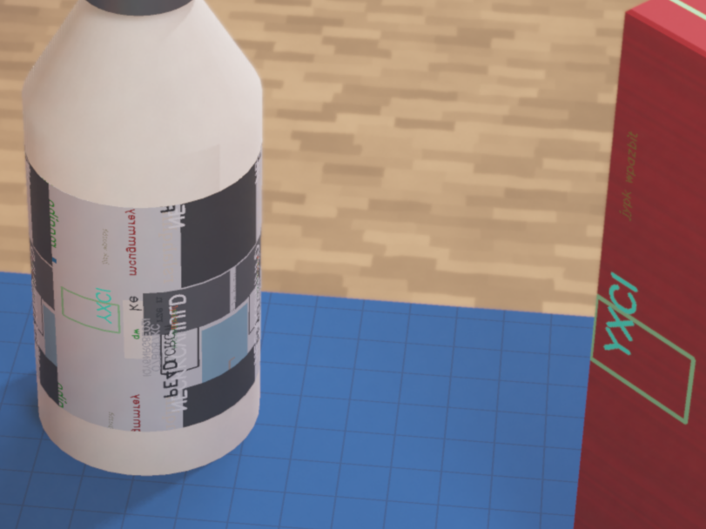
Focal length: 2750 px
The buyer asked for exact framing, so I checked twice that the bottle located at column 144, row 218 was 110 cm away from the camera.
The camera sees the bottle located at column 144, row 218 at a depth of 110 cm.
